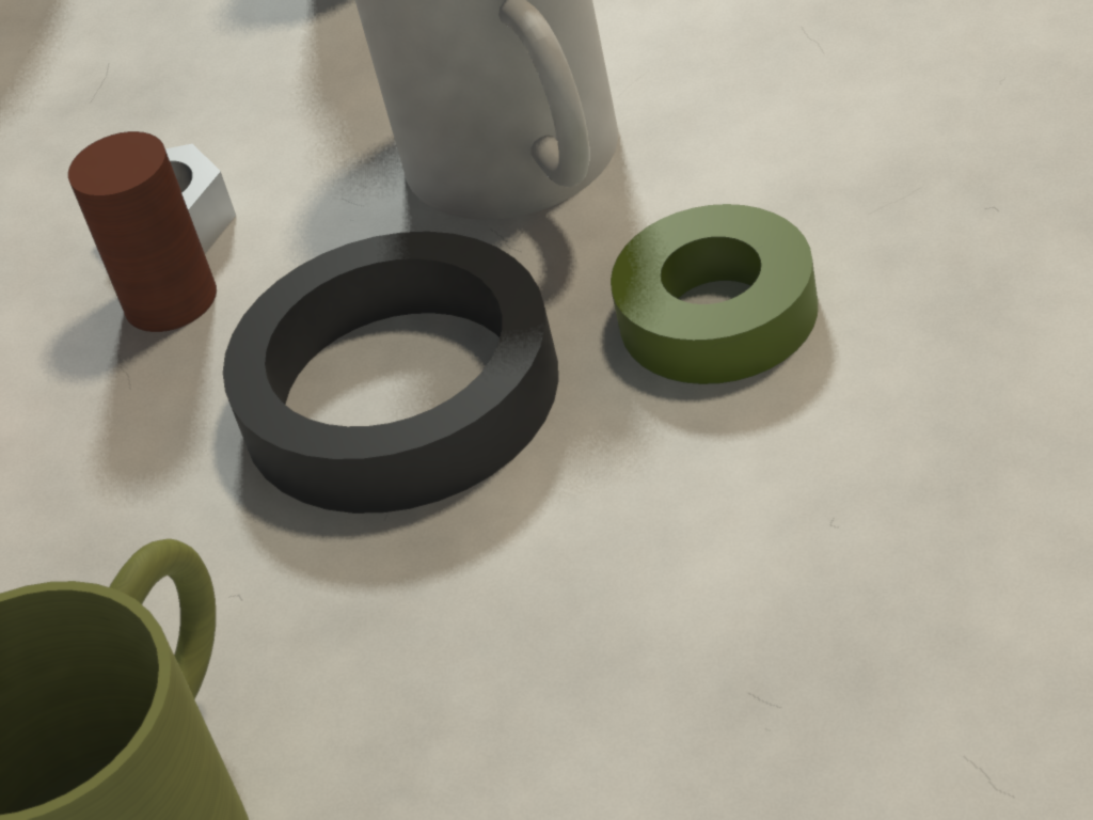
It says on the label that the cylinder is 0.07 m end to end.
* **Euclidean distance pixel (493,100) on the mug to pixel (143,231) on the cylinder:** 0.13 m
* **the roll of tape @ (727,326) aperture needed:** 0.06 m
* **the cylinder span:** 0.07 m
